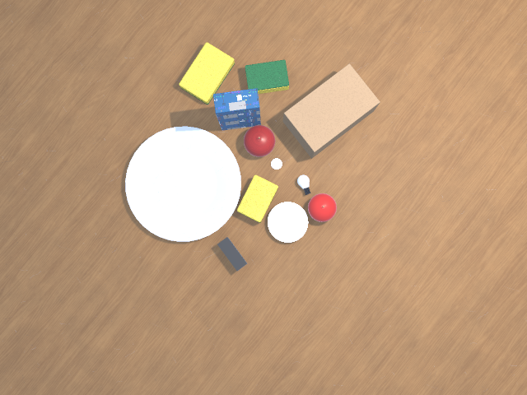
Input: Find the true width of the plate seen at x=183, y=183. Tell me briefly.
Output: 0.25 m
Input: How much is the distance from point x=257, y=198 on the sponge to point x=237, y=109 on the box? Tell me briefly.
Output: My estimate is 0.22 m.
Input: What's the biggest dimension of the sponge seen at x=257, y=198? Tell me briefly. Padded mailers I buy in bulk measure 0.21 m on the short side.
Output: It's 0.09 m long.
